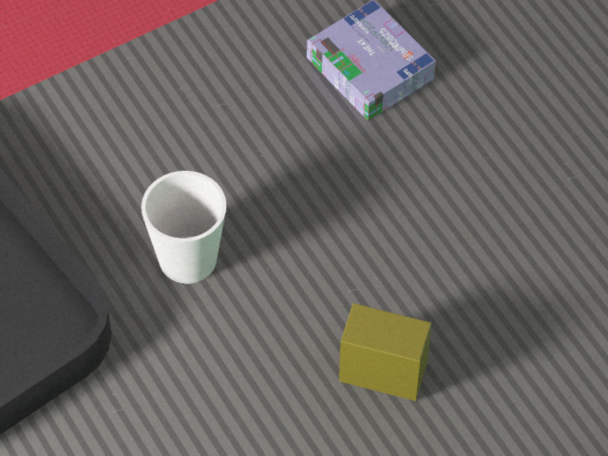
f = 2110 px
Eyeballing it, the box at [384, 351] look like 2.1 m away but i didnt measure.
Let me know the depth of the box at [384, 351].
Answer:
1.66 m, roughly.
